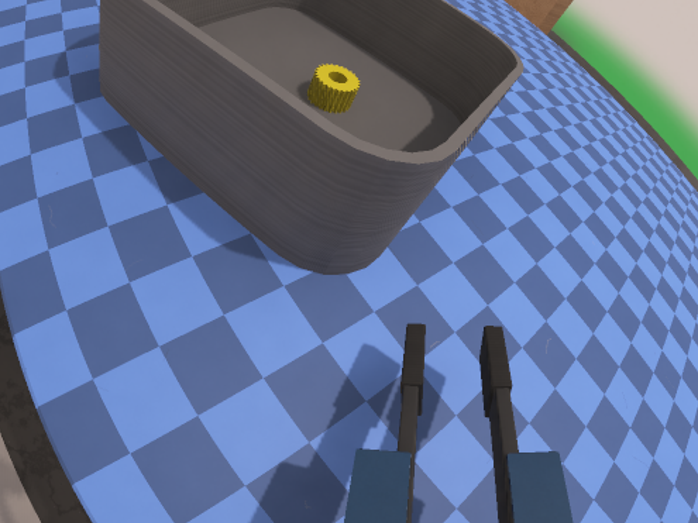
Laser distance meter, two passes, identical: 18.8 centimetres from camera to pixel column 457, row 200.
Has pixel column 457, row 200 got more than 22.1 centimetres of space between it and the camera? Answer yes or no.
no
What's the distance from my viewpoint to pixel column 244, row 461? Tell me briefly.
The depth of pixel column 244, row 461 is 10.2 centimetres.
